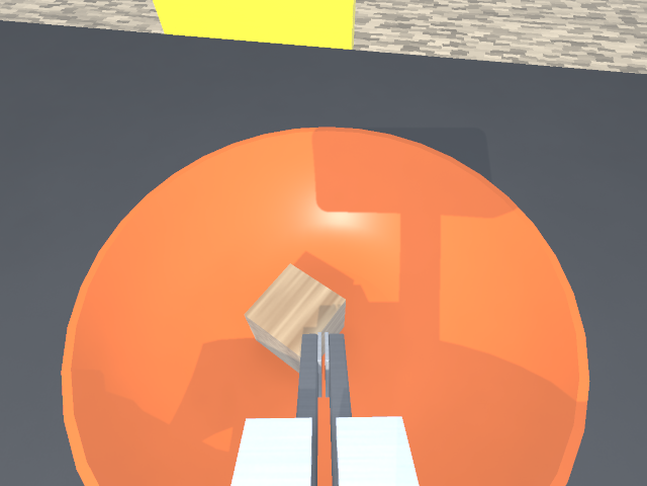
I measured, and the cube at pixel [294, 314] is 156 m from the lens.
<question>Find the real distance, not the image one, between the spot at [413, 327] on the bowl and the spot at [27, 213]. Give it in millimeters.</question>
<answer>236 mm</answer>
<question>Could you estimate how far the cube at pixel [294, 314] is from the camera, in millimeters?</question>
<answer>156 m can't be right. It looks like about 156 mm.</answer>
